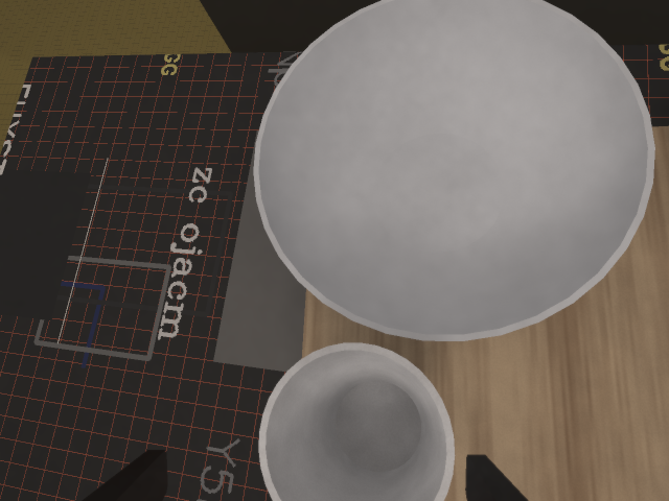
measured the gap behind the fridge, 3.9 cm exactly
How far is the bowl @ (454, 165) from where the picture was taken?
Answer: The depth is 30 cm.
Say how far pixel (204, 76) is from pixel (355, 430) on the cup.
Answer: About 27.8 cm apart.
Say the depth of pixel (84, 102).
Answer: It's roughly 38.2 cm from the lens.
